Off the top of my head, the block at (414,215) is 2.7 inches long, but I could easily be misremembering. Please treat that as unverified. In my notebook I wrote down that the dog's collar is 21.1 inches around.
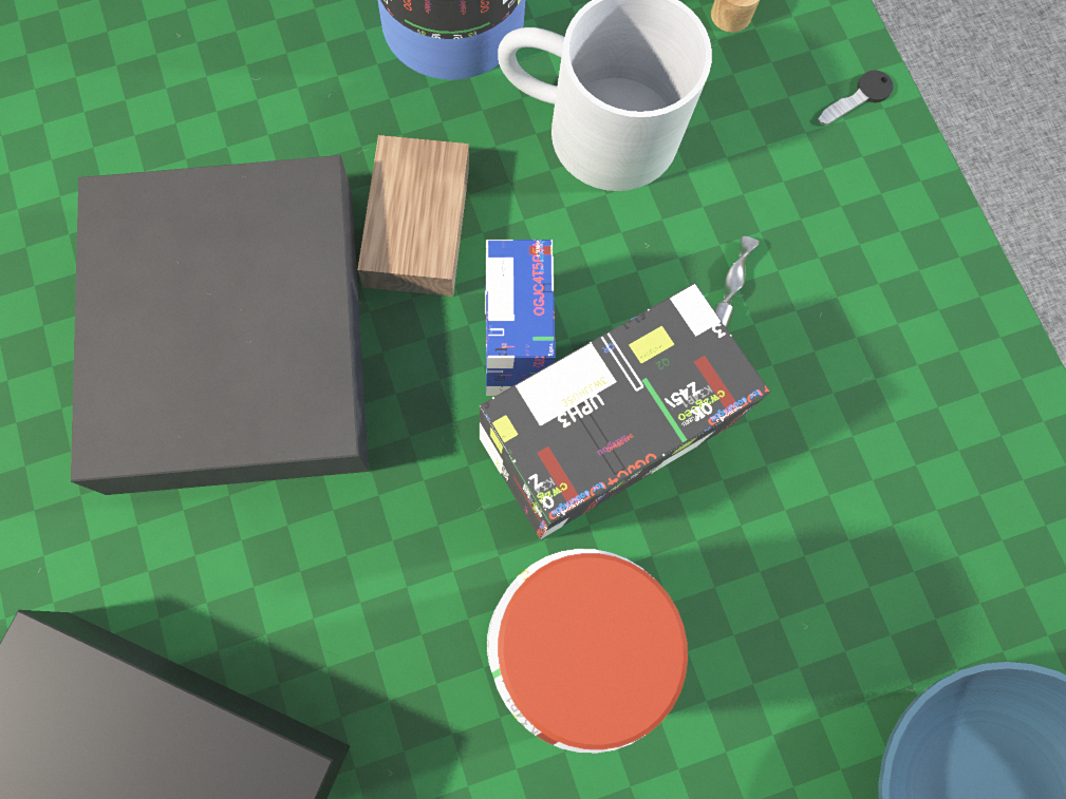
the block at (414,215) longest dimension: 3.4 inches
